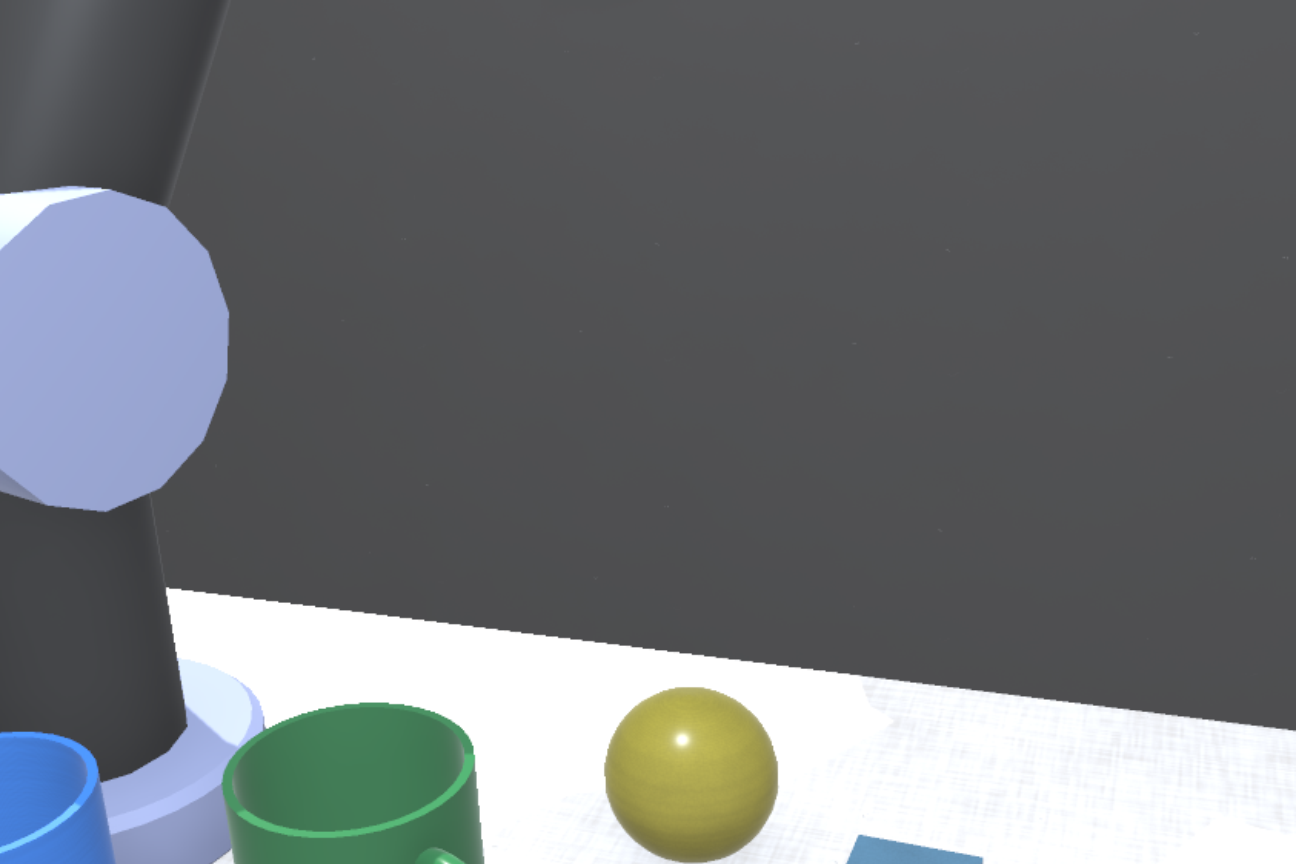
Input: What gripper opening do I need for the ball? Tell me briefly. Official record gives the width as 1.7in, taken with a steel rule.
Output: 1.7in
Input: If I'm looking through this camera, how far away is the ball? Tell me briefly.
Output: The depth is 15.2in.
